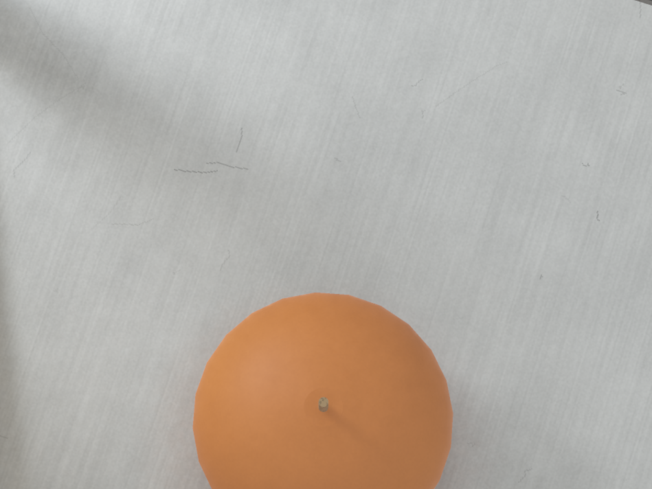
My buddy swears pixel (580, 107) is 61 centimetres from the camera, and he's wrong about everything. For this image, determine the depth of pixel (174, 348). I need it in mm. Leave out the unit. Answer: 684
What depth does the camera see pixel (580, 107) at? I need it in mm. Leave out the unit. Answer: 699
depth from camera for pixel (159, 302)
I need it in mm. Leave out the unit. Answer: 687
